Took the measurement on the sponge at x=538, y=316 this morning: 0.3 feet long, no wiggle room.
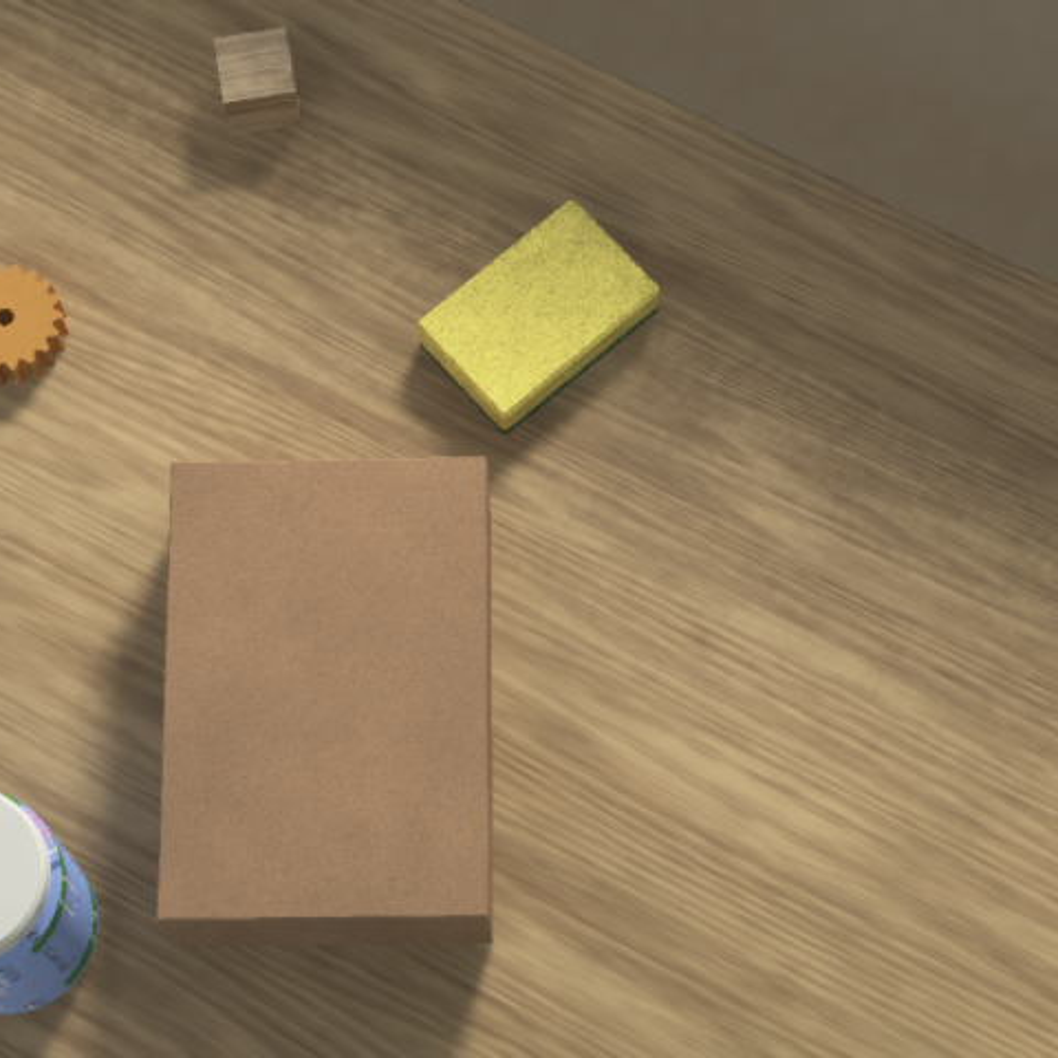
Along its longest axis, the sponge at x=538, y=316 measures 0.3 feet.
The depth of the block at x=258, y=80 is 4.2 feet.
